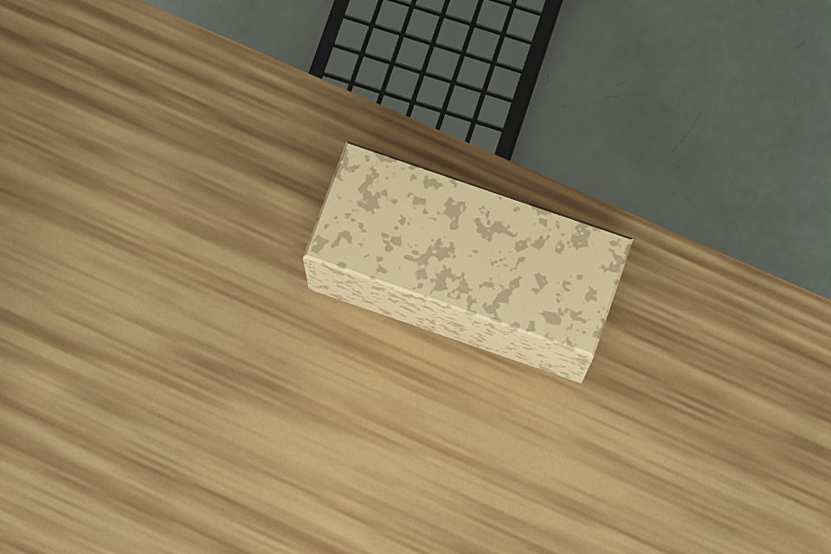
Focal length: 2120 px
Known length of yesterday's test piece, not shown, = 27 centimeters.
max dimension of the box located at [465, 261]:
8 centimeters
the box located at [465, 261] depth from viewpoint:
58 centimeters
